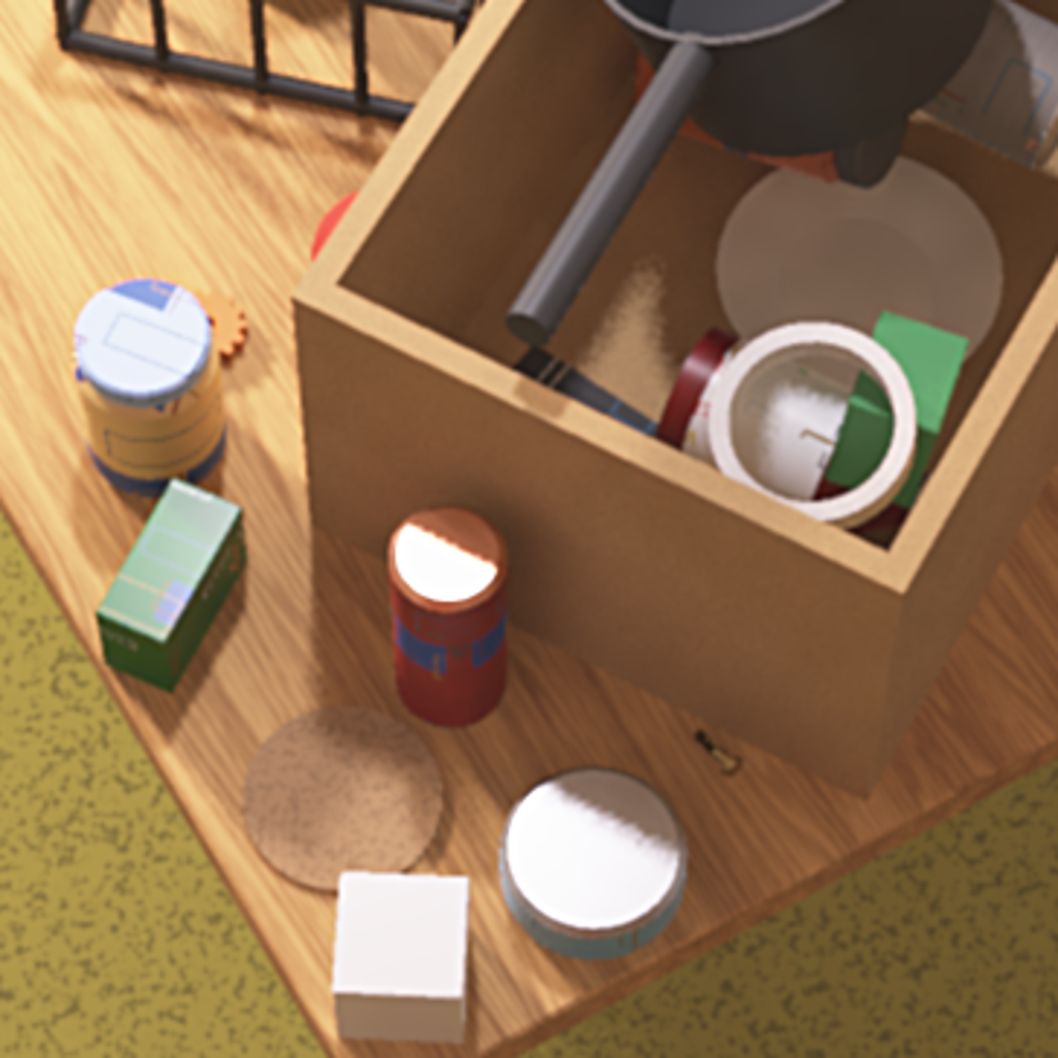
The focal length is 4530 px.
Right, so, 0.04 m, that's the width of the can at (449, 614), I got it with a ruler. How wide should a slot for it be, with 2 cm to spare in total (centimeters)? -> That would be 6 cm.
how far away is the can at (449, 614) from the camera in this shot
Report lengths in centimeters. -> The depth is 158 cm.
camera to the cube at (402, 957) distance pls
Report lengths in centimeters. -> It's 158 cm away.
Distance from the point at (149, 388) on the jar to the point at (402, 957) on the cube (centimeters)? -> It comes to 23 cm.
